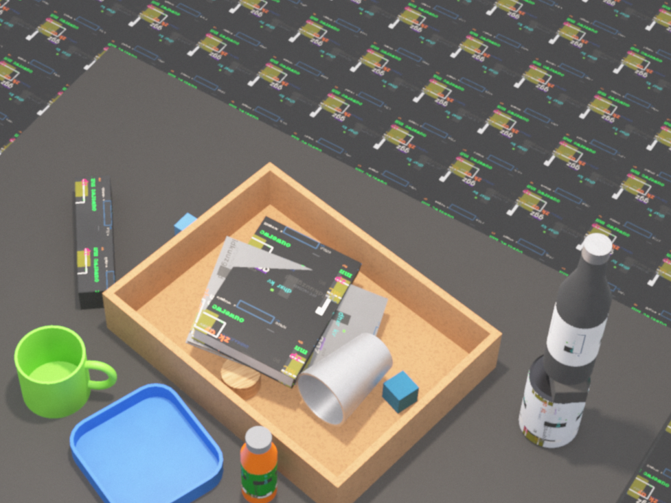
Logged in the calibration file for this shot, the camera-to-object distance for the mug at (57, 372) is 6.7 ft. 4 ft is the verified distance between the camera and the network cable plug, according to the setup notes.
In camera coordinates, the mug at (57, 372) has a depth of 6.7 ft.
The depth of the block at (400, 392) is 6.6 ft.
